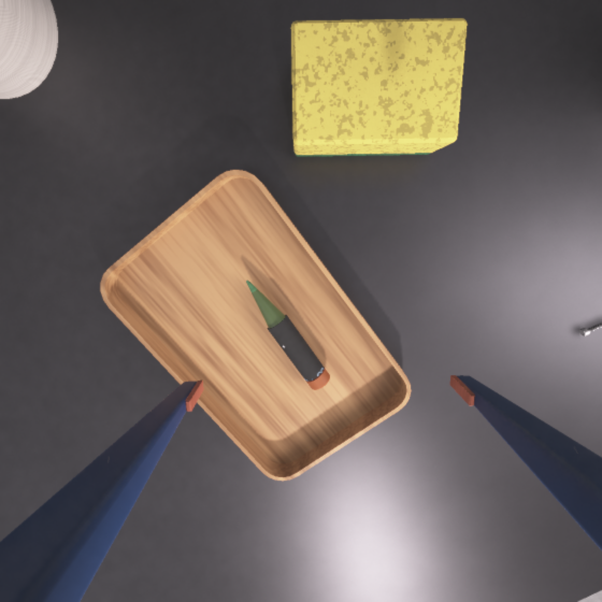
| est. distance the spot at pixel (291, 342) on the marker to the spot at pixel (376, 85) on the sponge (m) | 0.16 |
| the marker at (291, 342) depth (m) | 0.23 |
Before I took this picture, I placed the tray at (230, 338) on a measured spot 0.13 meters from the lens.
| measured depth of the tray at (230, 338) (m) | 0.13 |
